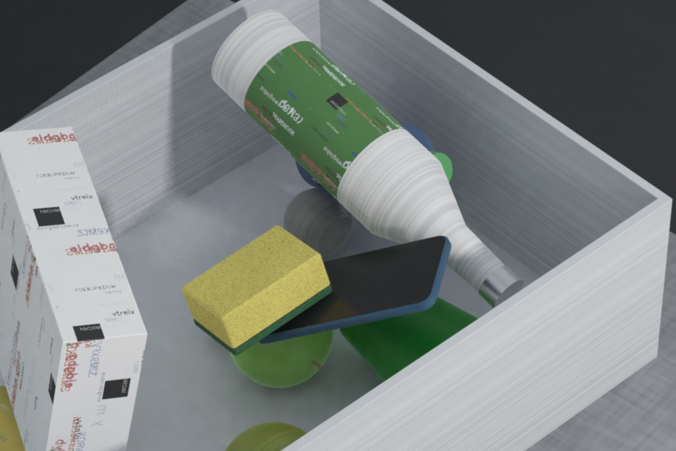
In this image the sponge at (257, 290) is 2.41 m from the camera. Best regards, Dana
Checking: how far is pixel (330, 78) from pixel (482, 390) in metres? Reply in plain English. Straight line: 0.39 m.
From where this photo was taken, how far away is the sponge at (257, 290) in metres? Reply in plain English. The depth is 2.41 m.
